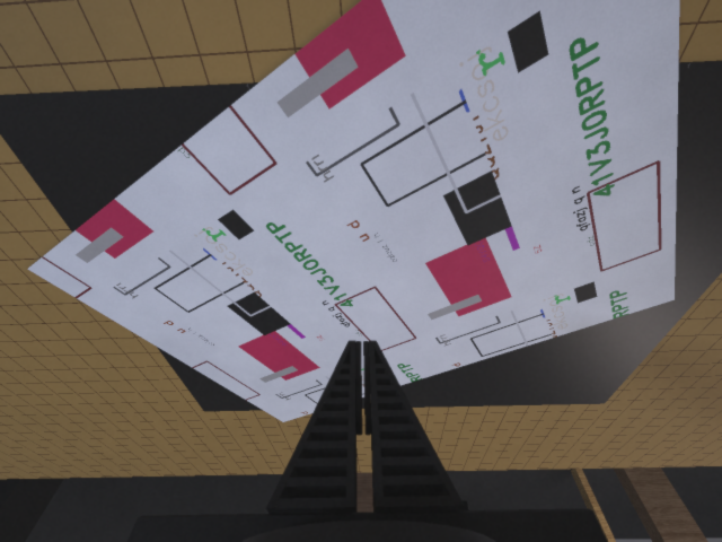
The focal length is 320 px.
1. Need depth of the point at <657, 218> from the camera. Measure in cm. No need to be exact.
15
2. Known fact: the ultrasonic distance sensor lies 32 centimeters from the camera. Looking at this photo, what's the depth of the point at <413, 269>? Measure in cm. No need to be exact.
17
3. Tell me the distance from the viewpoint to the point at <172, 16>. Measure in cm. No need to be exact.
11
